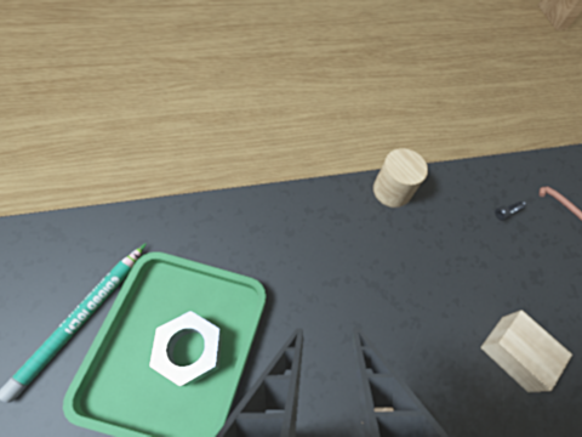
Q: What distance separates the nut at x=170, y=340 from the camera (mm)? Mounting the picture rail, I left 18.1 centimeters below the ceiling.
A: 246 millimeters
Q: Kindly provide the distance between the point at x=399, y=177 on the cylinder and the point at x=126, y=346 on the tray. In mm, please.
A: 233 millimeters
